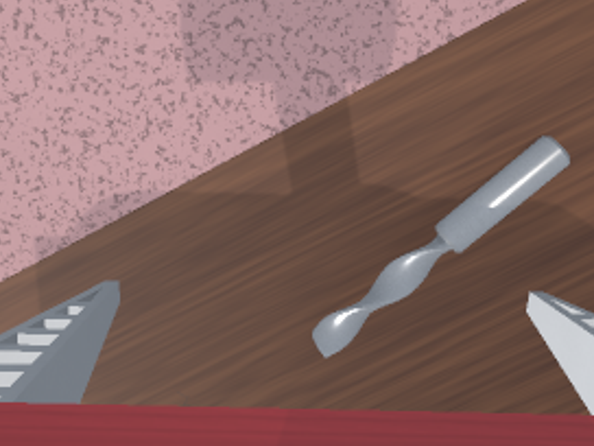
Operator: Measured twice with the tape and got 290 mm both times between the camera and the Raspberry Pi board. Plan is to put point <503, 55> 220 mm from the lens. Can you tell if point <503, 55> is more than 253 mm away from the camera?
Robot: No.
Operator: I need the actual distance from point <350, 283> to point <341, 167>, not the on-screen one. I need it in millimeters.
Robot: 38
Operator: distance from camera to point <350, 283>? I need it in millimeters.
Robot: 208
